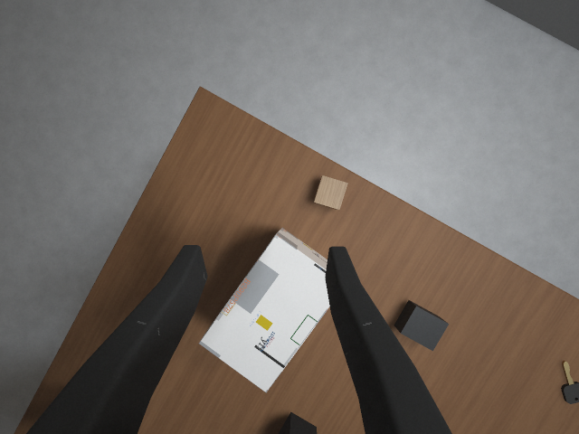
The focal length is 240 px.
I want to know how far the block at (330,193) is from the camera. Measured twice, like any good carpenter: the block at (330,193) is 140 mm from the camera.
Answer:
140 mm
